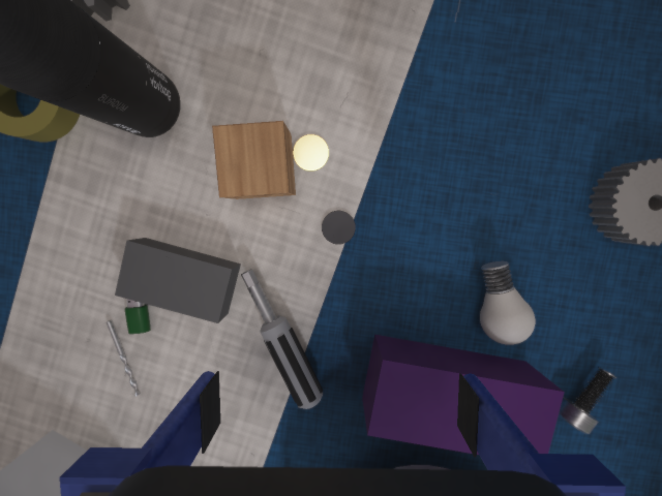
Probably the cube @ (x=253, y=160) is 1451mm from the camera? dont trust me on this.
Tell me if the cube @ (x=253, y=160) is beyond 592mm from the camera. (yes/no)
No
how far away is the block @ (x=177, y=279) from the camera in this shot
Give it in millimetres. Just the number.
231
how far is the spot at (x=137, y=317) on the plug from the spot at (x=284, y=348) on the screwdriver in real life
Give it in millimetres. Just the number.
102
